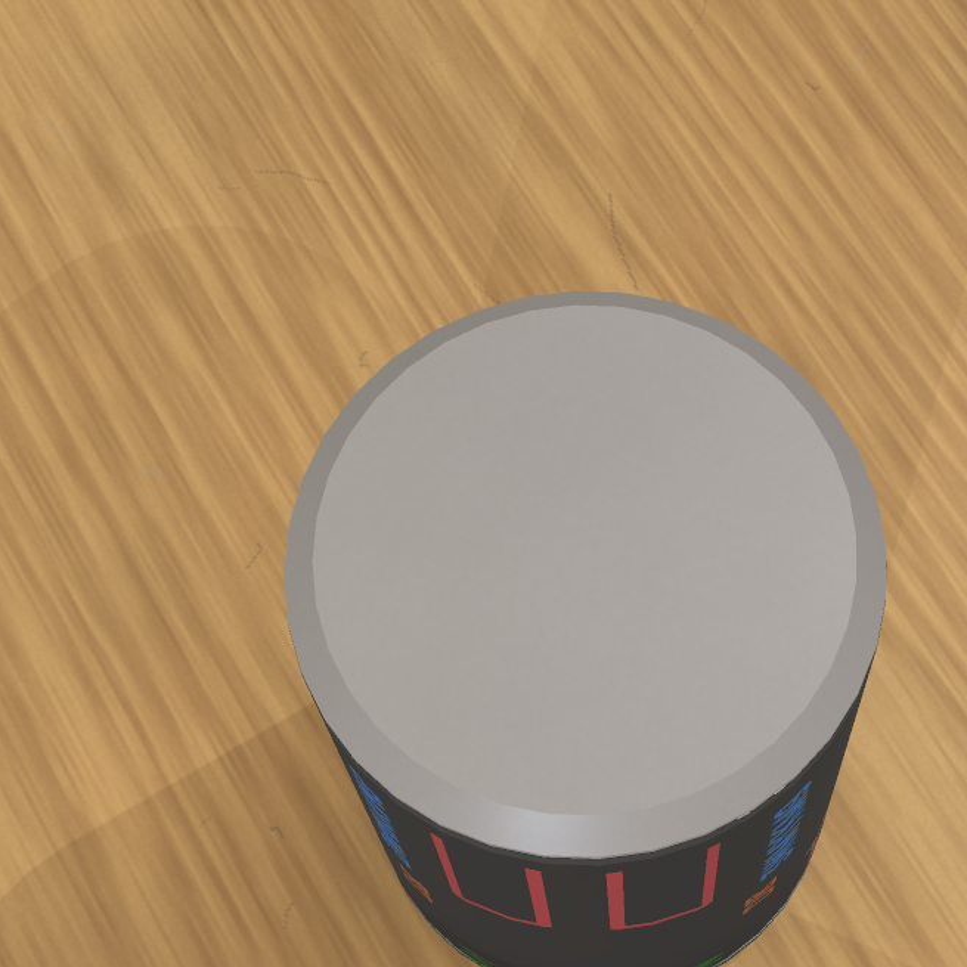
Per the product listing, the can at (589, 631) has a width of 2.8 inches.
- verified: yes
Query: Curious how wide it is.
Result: 2.8 inches
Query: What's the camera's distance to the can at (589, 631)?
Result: 10.7 inches
